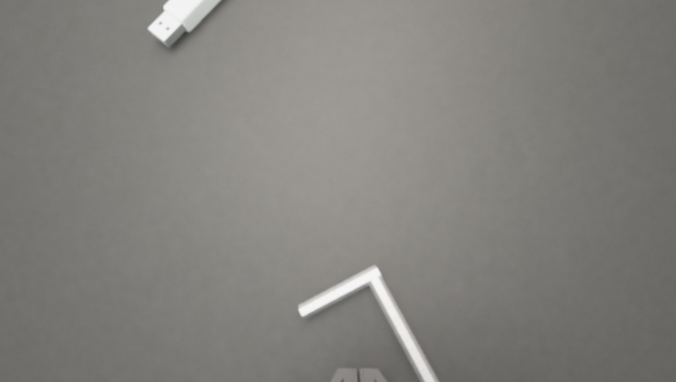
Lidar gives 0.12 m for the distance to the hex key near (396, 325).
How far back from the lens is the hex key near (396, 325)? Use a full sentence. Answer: The z-distance from the camera to the hex key near (396, 325) is 0.12 m.
